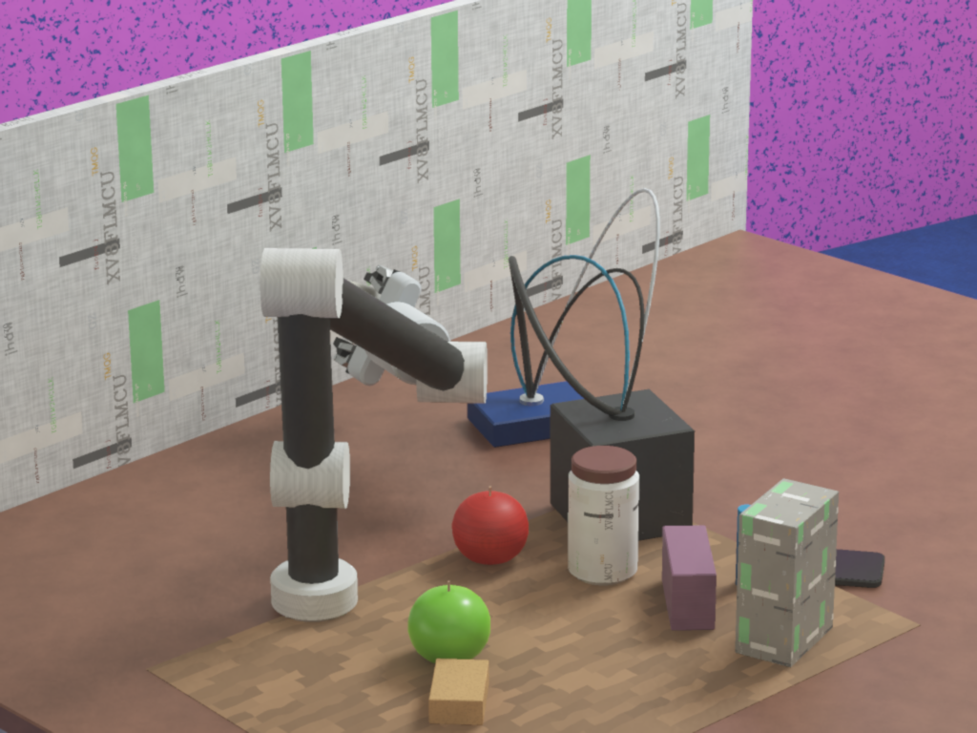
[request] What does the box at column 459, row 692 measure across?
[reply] roughly 0.05 metres
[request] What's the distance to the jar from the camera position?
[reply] roughly 2.84 metres
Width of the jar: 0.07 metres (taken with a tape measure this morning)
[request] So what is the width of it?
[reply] 0.07 metres
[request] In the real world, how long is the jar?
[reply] roughly 0.14 metres
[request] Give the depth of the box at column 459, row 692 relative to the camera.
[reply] roughly 2.65 metres
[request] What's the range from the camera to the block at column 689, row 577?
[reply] roughly 2.8 metres
